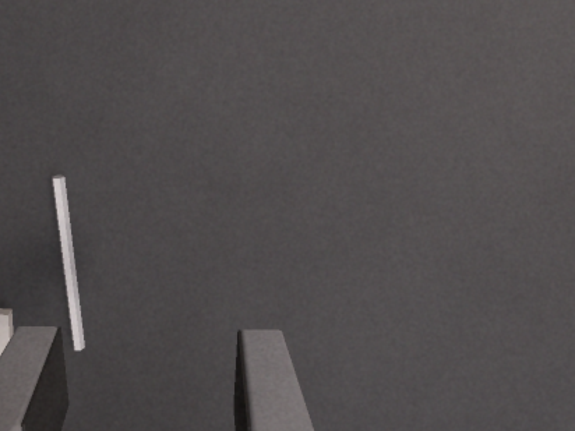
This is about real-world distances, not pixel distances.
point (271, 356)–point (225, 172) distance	11 cm
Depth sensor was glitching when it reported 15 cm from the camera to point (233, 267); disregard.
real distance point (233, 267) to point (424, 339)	9 cm
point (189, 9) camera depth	19 cm
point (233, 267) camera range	23 cm
